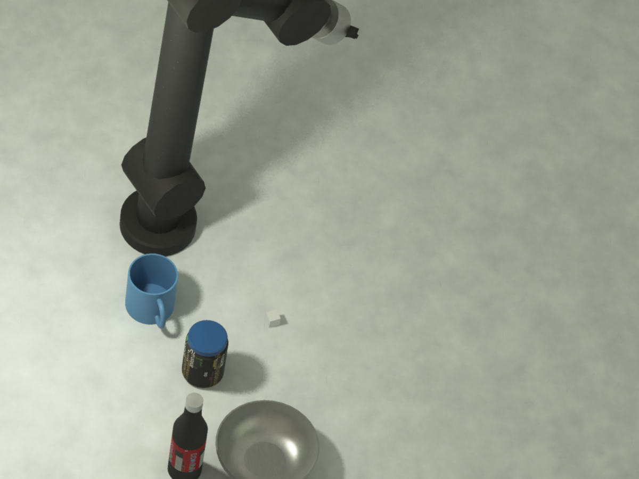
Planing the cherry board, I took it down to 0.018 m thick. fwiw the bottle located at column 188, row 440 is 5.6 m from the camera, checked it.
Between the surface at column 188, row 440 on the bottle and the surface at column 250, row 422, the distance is 0.2 m.
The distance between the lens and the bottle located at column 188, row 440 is 5.6 m.
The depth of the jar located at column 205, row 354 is 5.8 m.
